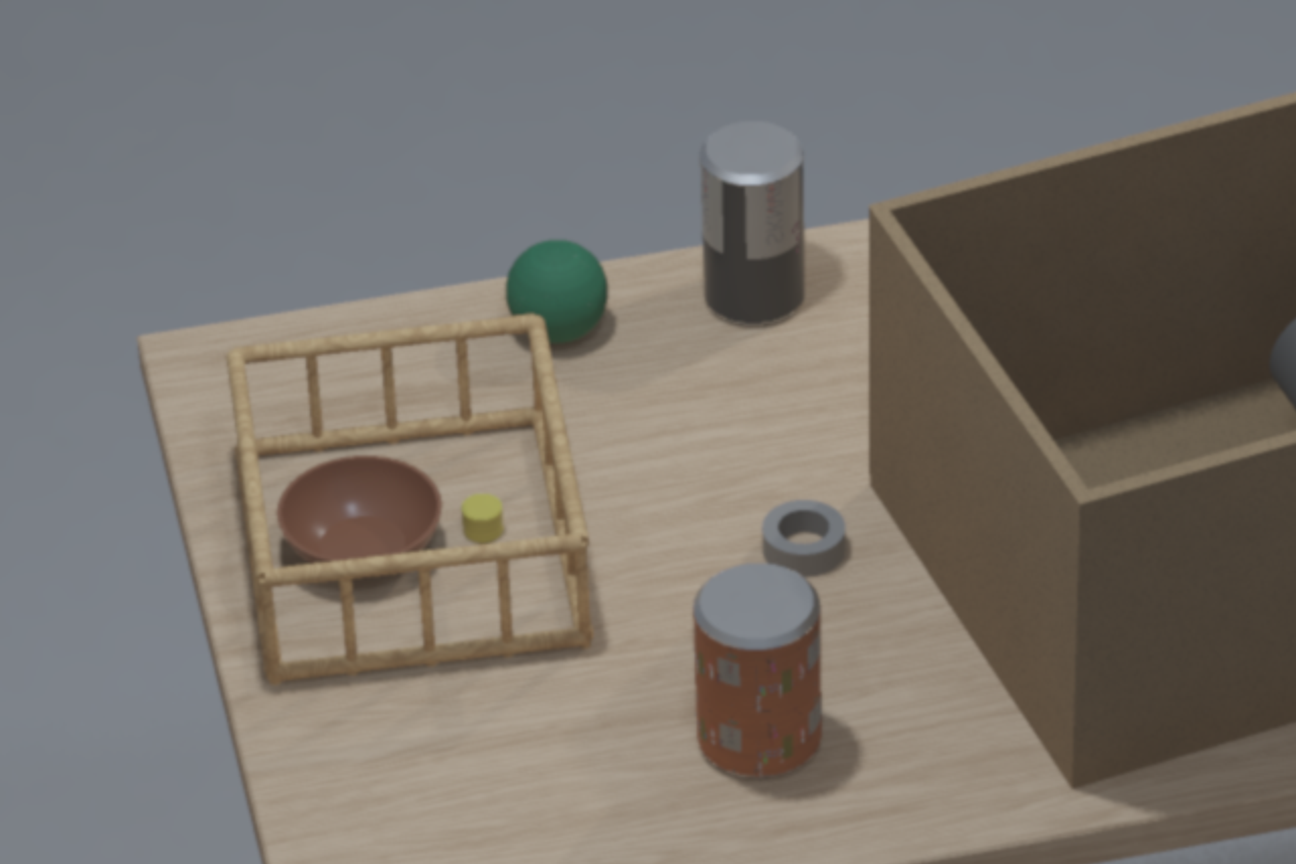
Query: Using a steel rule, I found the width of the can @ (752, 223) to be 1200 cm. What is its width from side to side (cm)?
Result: 1200 cm can't be right. It looks like about 6 cm.
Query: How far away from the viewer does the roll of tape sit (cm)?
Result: Roughly 343 cm from the viewpoint.
